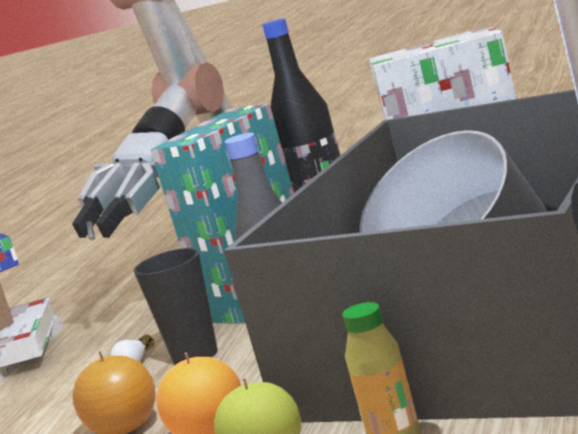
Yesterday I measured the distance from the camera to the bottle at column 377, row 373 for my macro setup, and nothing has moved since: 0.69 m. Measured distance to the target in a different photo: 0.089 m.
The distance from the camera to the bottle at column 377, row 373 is 0.69 m.
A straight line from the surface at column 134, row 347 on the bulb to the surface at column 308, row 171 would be 0.245 m long.
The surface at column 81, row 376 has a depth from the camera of 0.823 m.
